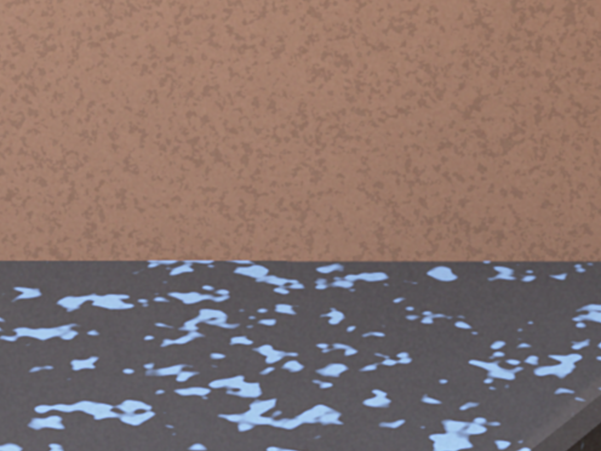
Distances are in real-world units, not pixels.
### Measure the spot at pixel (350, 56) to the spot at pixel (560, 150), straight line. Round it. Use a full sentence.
Going straight from the spot at pixel (350, 56) to the spot at pixel (560, 150) covers 4cm.

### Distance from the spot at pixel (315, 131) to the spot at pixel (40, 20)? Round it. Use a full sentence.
The direct distance between the spot at pixel (40, 20) and the spot at pixel (315, 131) works out to 4cm.

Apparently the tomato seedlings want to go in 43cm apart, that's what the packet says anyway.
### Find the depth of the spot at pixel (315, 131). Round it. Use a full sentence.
The camera sees the spot at pixel (315, 131) at a depth of 31cm.

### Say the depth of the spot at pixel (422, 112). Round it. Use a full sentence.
Along the camera's viewing axis, the spot at pixel (422, 112) is 31cm out.

